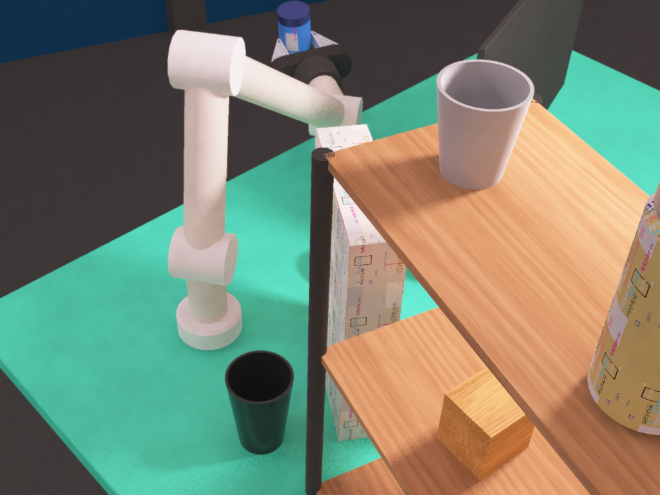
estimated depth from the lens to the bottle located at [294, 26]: 1.406 m.
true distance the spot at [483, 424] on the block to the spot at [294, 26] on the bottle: 0.869 m.
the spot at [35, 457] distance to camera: 2.114 m.
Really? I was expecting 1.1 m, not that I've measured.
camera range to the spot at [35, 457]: 2.114 m.
